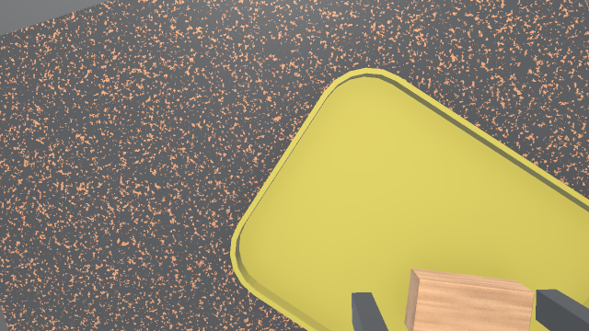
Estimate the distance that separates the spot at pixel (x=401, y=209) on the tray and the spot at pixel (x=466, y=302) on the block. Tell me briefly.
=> My estimate is 5.3cm.
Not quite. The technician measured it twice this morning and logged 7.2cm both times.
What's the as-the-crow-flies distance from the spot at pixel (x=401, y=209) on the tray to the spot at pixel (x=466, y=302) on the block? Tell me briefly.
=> It comes to 7.2cm.
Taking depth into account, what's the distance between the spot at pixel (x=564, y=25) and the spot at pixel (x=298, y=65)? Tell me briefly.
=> 18.4cm
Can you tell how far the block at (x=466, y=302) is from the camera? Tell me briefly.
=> 25.9cm.
